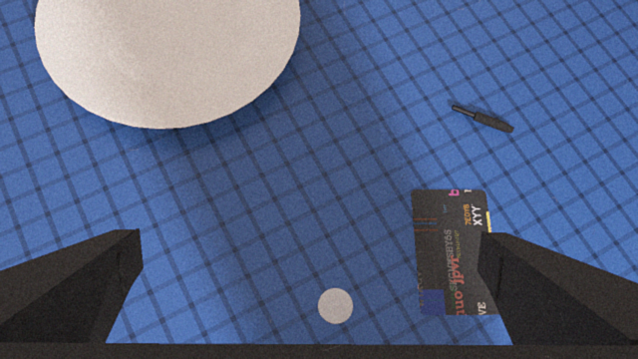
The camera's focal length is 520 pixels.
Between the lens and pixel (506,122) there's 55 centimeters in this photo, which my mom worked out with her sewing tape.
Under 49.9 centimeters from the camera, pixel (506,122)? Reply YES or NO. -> NO
